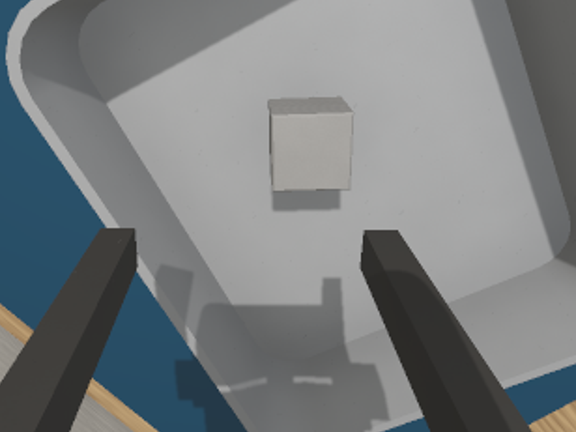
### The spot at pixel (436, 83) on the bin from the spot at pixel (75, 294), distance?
Around 19.8 cm.

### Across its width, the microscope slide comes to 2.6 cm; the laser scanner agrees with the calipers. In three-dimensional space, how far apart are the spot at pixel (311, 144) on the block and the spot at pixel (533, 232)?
Around 14.6 cm.

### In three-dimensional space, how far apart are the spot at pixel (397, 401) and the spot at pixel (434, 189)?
Around 10.9 cm.

